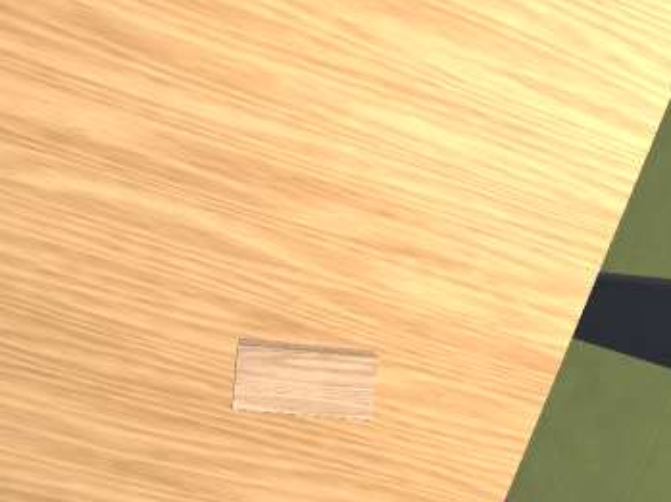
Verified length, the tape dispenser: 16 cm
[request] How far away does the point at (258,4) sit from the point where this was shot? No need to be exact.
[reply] 33 cm.
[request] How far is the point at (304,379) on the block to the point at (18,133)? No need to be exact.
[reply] 22 cm.
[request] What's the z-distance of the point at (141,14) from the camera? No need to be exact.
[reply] 32 cm.
